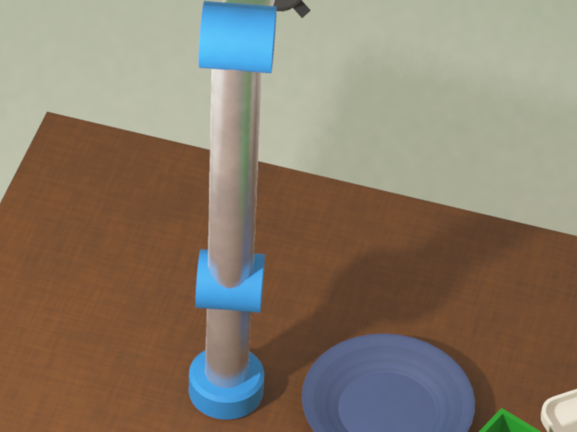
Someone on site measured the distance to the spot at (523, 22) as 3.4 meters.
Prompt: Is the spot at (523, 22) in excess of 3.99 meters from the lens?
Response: Nope

